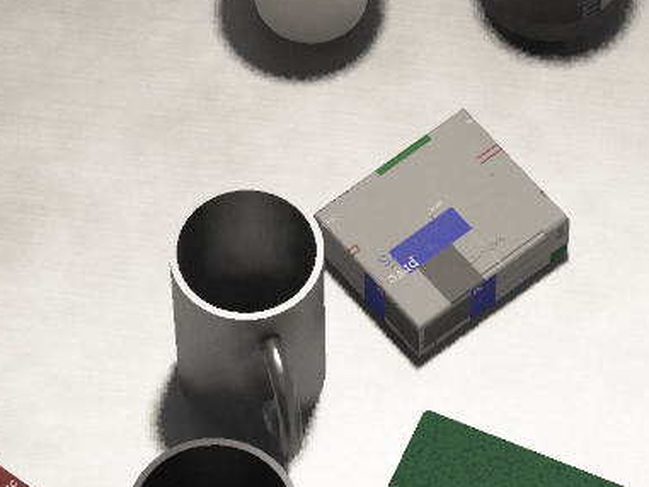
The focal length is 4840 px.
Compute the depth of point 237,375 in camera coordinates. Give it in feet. 6.8
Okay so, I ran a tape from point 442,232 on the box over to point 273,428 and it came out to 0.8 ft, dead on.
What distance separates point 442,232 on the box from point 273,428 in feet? 0.8
